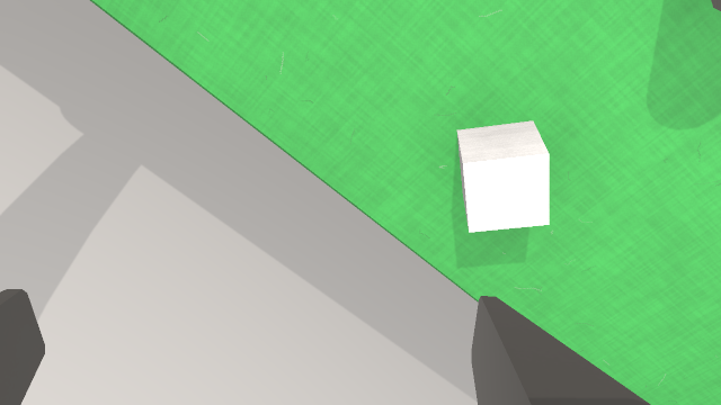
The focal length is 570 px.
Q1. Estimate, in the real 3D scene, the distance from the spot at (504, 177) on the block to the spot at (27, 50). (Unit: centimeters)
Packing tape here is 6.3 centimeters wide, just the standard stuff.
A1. 53.2

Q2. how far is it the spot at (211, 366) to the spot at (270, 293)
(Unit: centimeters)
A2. 12.4

